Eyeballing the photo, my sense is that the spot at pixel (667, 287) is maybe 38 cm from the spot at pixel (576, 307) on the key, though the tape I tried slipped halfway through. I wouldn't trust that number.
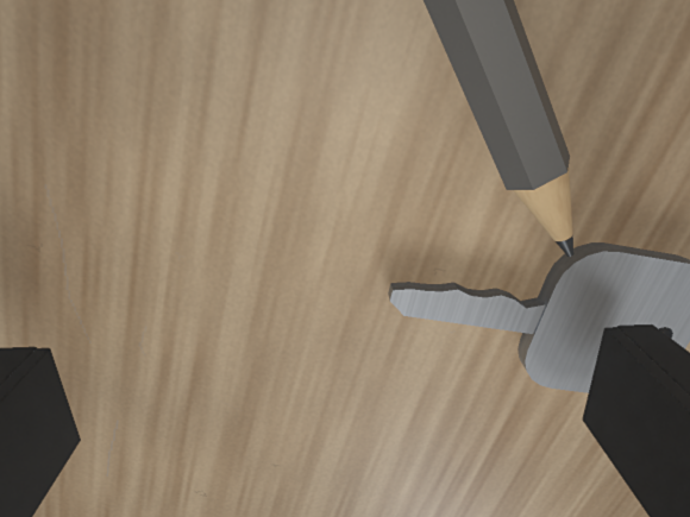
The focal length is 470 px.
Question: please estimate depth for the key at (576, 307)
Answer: Roughly 7.8 cm

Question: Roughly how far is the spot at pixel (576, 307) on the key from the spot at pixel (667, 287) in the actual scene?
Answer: Roughly 1.5 cm

